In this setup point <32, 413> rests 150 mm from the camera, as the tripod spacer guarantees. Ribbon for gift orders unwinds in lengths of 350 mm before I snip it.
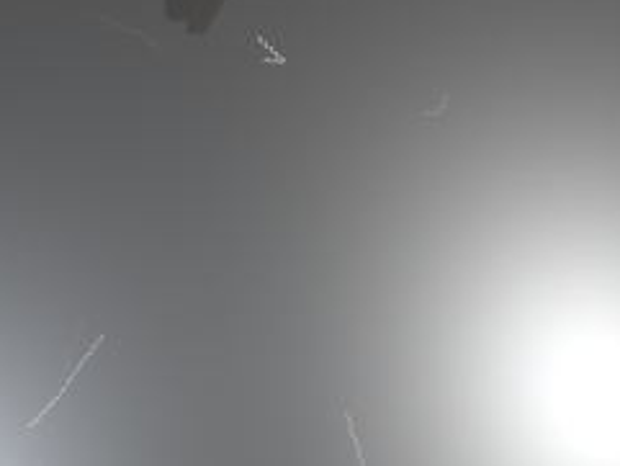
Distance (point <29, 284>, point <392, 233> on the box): 43 mm
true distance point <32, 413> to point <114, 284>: 22 mm
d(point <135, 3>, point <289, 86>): 18 mm
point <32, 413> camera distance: 150 mm
